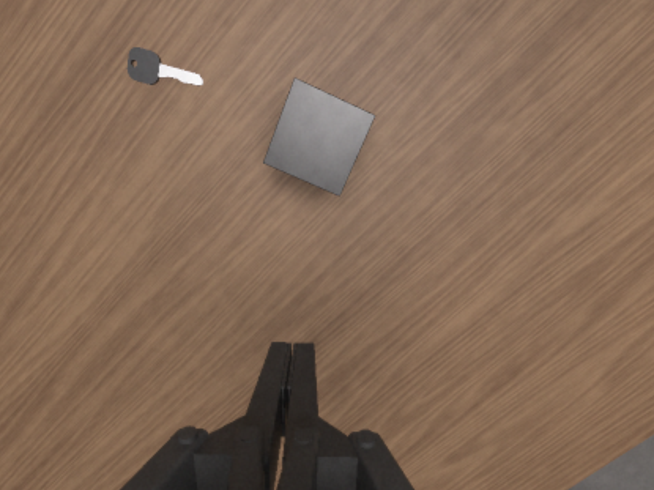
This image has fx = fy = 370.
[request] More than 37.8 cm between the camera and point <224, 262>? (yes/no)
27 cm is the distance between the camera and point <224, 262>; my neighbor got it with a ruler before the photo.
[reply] no
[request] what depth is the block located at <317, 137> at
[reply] That's 20.5 cm.
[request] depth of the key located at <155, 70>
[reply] It's 23.5 cm away.
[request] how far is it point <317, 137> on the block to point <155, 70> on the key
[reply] Straight line: 11.8 cm.
